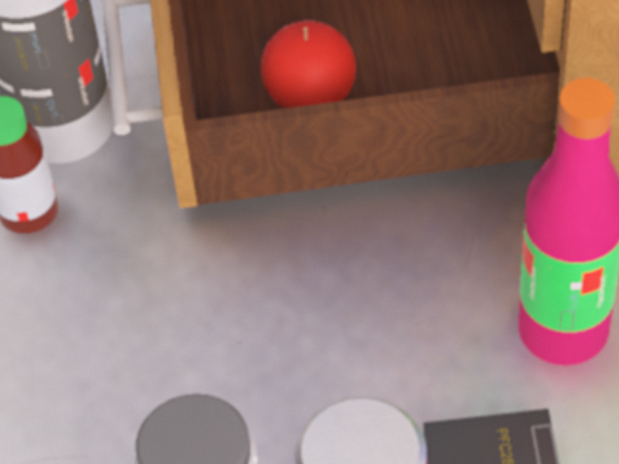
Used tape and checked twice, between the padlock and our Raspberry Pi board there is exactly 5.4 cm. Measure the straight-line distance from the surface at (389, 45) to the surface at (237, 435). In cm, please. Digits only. 40.3
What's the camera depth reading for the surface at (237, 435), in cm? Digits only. 104.3
